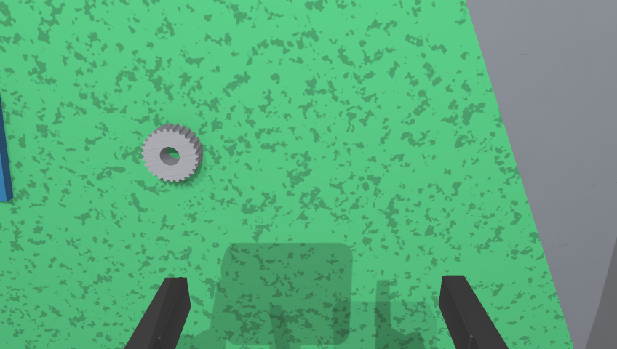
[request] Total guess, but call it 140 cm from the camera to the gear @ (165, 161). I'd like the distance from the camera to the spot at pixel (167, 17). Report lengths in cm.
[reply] 21.7 centimetres
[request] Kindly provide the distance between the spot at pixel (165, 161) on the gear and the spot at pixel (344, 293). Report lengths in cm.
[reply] 13.9 centimetres
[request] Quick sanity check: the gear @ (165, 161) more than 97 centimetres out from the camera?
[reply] nope
